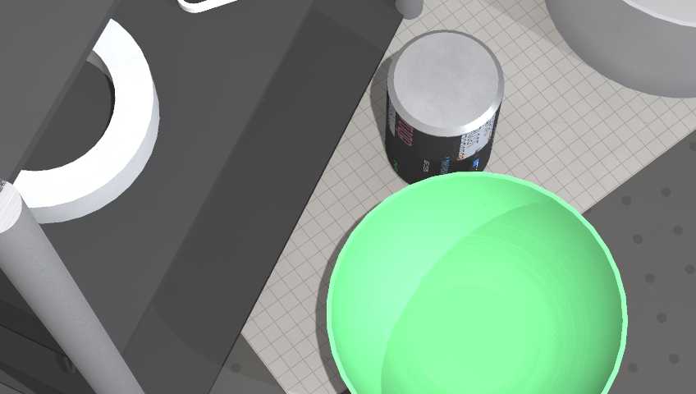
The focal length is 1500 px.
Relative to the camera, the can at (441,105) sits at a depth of 94 centimetres.
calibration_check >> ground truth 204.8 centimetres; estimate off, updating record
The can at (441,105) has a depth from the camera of 204.8 centimetres.
